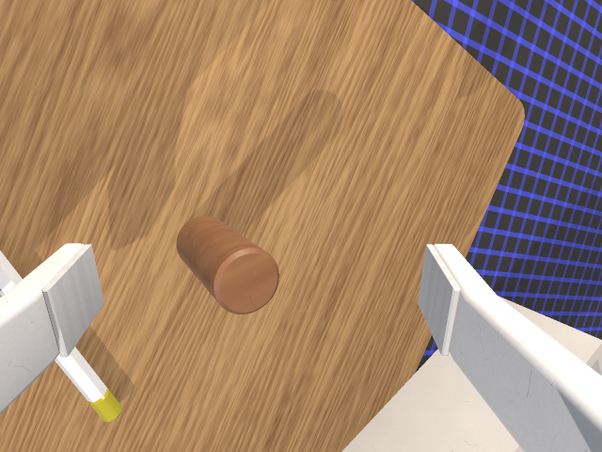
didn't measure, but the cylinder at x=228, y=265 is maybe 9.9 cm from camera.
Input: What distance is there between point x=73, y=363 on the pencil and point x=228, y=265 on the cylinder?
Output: 7.3 cm
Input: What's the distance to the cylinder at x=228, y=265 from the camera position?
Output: 12.6 cm
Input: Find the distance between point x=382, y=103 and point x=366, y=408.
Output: 16.3 cm
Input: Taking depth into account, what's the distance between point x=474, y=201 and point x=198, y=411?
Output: 18 cm
